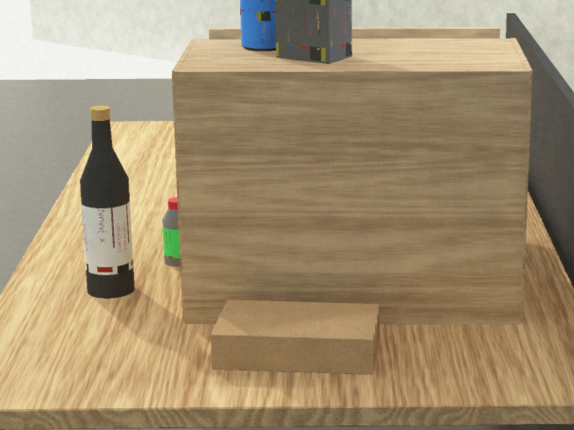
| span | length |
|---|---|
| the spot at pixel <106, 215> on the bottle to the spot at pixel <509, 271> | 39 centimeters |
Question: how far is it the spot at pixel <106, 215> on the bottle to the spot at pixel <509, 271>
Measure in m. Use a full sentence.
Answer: In the real scene, the spot at pixel <106, 215> on the bottle and the spot at pixel <509, 271> are separated by 0.39 meters, point to point.

